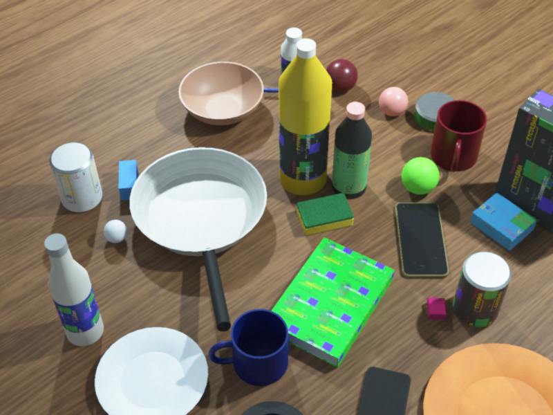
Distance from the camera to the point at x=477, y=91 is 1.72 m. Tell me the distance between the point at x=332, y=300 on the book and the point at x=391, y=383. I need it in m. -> 0.16 m.
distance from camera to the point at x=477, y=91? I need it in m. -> 1.72 m.
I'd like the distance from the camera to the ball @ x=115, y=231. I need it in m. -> 1.45 m.
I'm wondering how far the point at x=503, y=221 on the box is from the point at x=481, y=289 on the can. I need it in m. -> 0.22 m.
